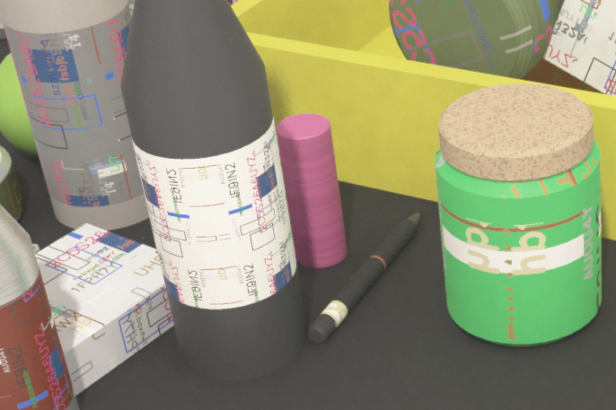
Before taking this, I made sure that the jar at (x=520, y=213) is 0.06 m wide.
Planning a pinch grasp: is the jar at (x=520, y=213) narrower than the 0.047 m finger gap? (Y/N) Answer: N
